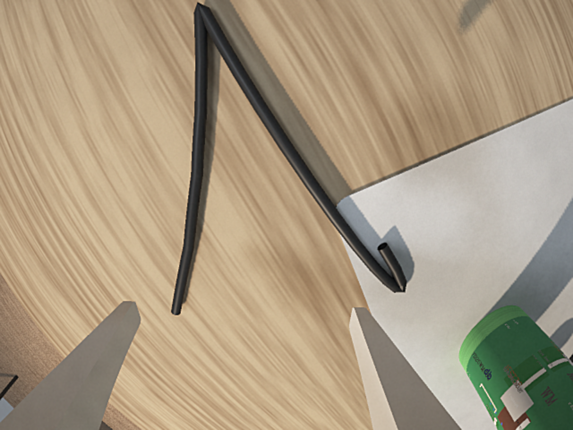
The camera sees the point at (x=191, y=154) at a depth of 14.1cm.
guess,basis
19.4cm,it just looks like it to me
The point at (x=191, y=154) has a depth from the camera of 14.1cm.
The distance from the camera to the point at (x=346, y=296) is 16.6cm.
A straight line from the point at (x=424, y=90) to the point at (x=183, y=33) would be 12.4cm long.
